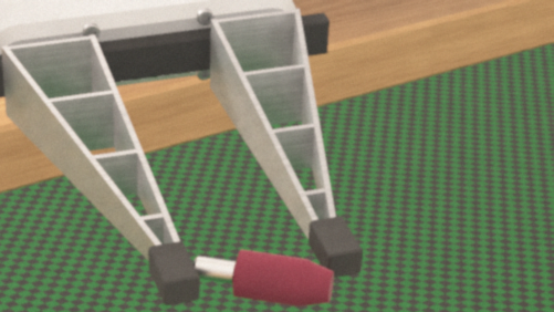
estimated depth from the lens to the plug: 418 millimeters
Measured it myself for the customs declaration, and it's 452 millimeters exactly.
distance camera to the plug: 452 millimeters
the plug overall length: 37 millimeters
